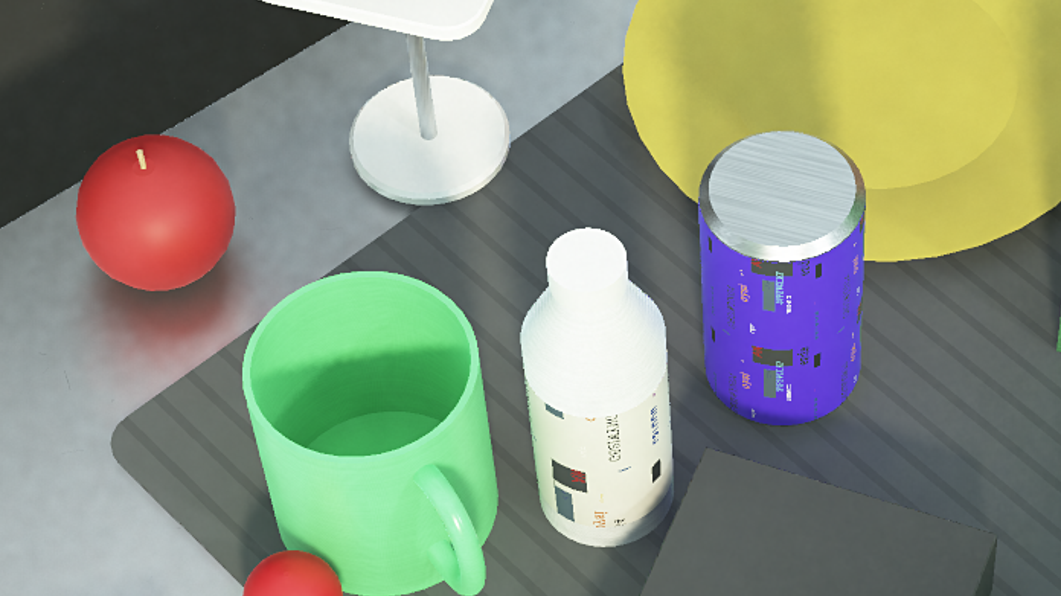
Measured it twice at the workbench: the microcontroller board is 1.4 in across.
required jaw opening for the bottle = 2.2 in.
